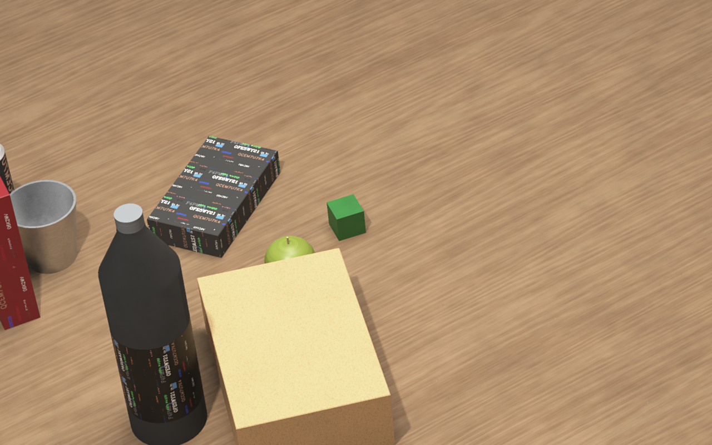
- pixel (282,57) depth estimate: 275 centimeters
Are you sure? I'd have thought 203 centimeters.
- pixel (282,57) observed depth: 275 centimeters
